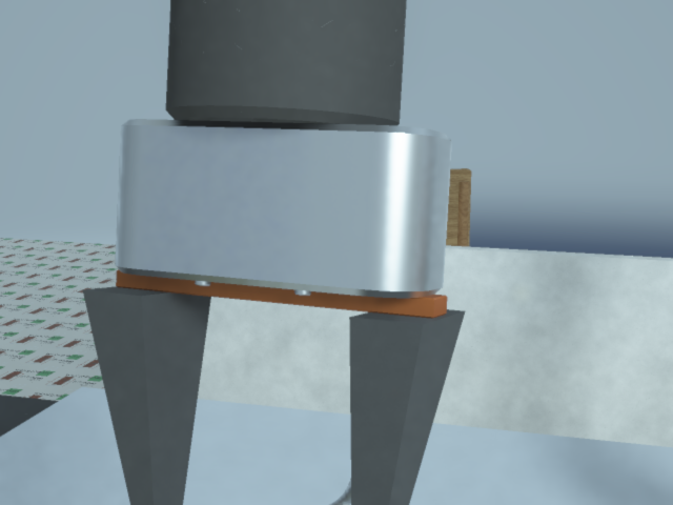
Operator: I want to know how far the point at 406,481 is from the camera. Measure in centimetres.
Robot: 30.9 centimetres
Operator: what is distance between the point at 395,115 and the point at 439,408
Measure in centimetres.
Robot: 117.1 centimetres
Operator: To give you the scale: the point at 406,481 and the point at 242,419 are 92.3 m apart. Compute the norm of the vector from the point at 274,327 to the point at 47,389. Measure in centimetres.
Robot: 219 centimetres
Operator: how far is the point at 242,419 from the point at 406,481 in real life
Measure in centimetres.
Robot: Roughly 92.3 centimetres. The 92.3 m figure must have the wrong number or unit.
